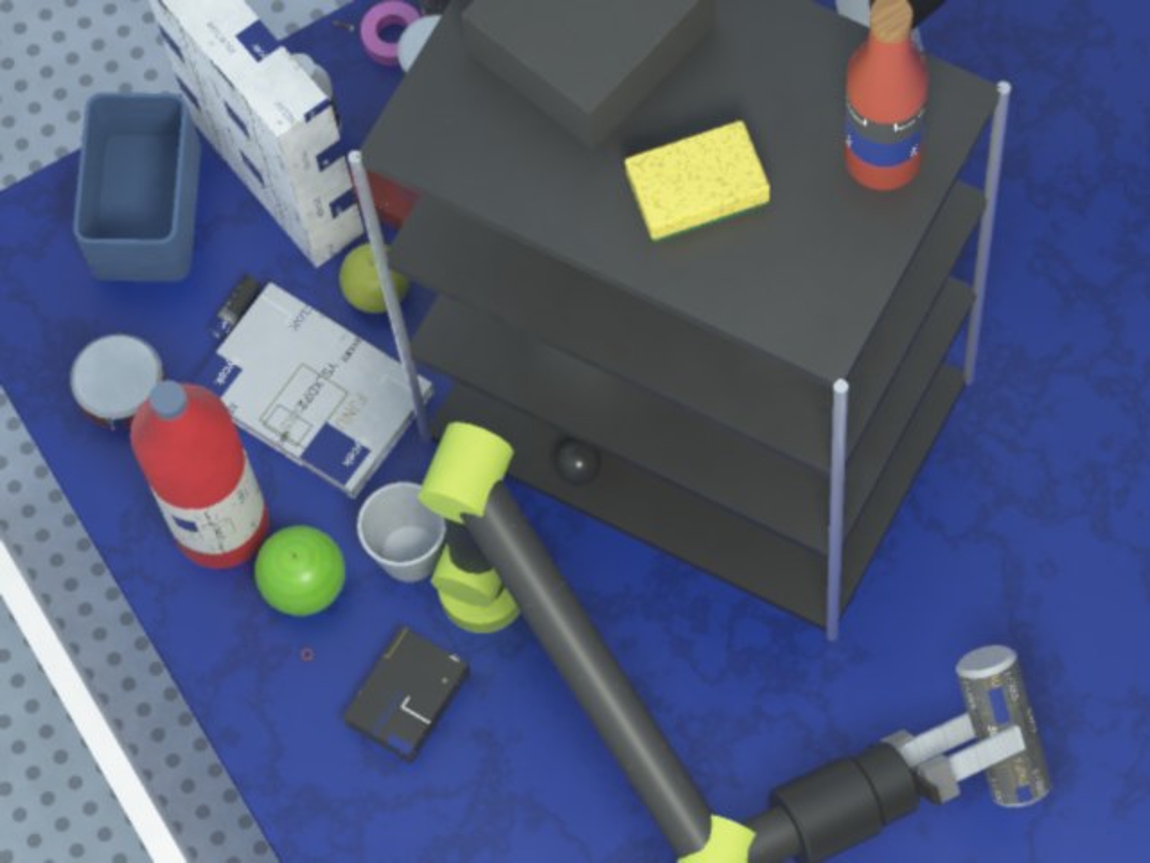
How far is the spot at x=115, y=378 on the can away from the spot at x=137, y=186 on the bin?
0.21 m
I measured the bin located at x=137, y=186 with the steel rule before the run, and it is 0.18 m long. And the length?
0.18 m
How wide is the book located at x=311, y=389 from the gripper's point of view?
0.13 m
